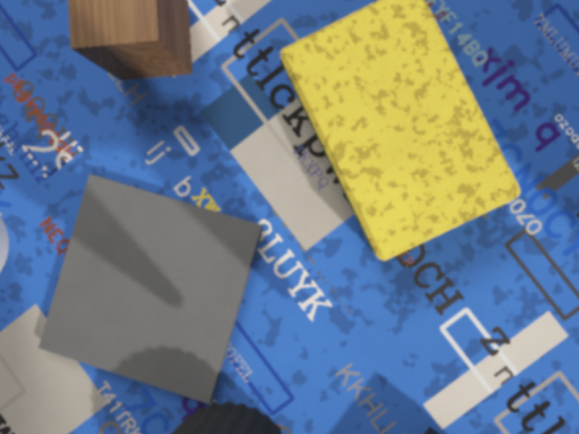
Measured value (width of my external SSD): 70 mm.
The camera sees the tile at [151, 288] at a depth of 180 mm.
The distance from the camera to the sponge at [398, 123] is 146 mm.
